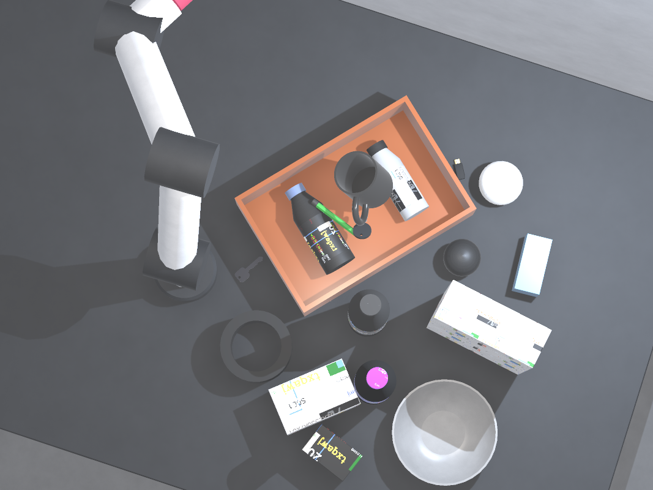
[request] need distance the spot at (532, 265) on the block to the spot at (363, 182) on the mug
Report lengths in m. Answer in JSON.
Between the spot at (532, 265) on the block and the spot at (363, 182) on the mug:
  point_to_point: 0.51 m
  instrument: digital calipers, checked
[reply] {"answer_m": 0.51}
